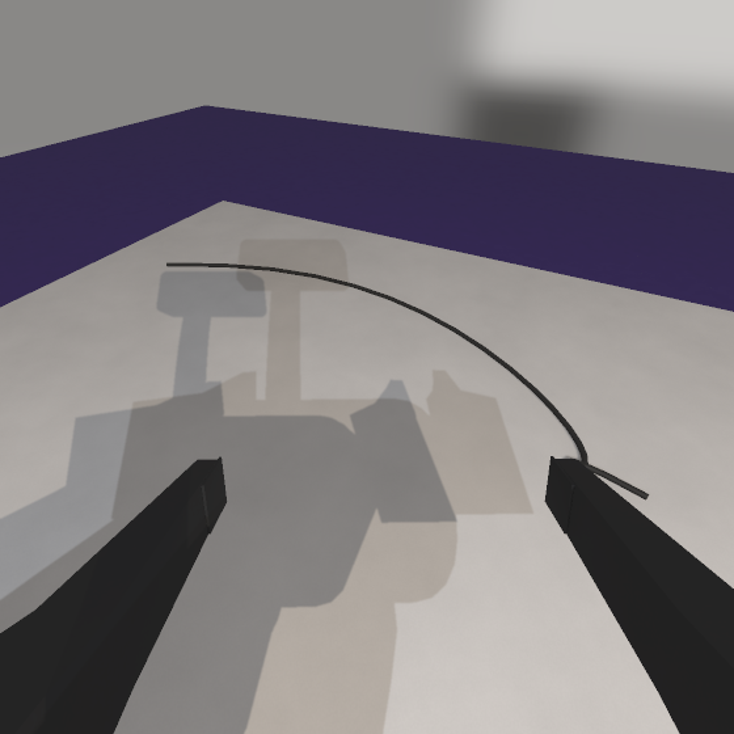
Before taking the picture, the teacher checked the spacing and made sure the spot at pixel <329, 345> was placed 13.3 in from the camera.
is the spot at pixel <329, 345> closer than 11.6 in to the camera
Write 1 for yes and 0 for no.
0
